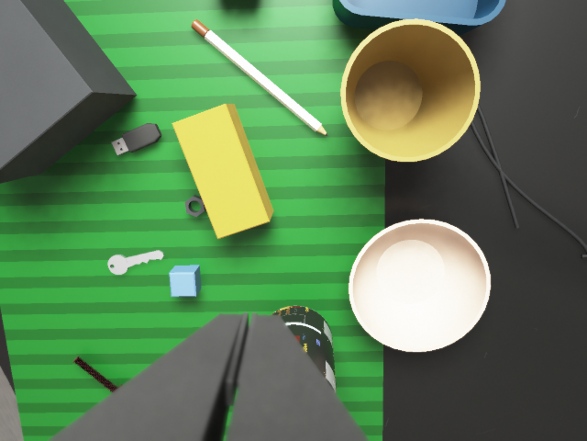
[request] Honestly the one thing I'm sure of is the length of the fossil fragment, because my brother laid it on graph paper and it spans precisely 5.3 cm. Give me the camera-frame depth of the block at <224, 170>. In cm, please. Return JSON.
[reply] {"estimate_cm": 38.2}
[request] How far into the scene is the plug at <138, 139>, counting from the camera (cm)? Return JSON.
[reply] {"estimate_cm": 41.2}
